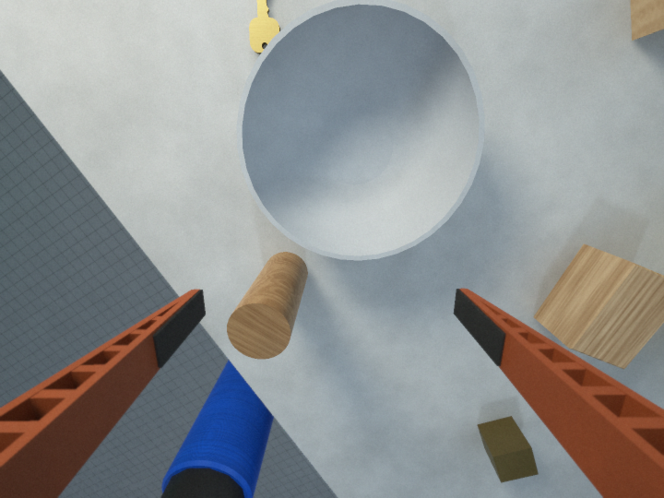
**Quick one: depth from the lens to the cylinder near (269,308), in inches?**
6.3 inches.

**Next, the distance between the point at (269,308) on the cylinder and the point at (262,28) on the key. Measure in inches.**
6.8 inches.

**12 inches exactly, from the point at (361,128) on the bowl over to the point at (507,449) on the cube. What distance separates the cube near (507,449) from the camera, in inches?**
10.8 inches.

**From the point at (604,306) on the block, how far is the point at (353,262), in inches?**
7.1 inches.

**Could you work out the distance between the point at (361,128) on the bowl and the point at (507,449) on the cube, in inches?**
12 inches.

